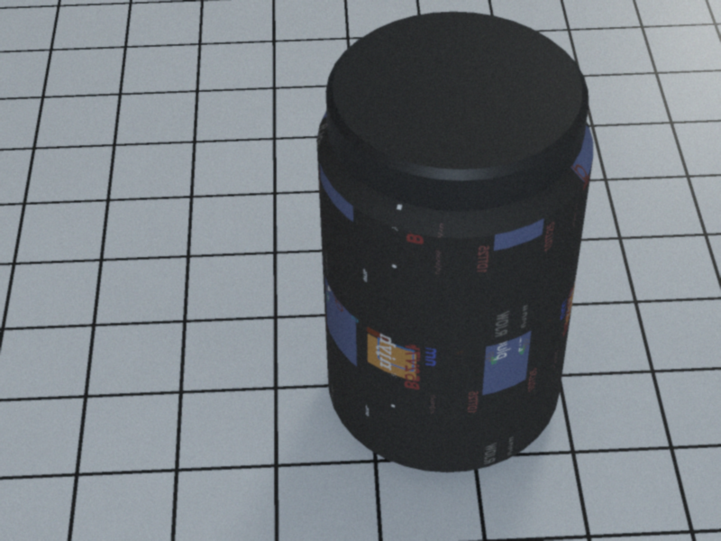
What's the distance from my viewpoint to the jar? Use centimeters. 37.5 cm
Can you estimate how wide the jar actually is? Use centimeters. 7.6 cm
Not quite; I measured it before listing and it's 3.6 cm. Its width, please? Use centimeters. 3.6 cm
